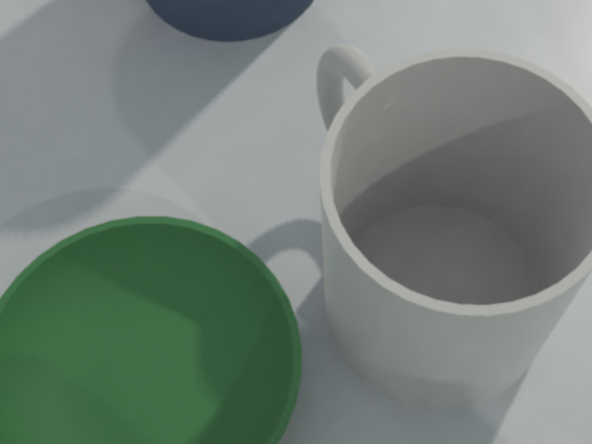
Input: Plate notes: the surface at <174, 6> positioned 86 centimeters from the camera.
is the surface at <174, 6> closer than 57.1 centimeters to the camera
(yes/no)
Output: No
